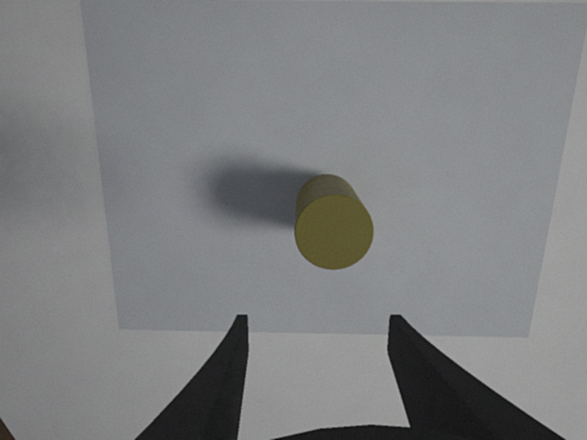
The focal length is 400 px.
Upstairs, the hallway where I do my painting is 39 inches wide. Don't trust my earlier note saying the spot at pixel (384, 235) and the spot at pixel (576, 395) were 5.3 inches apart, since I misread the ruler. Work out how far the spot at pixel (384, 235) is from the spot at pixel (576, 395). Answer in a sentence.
A string stretched from the spot at pixel (384, 235) to the spot at pixel (576, 395) would measure 9.2 inches.

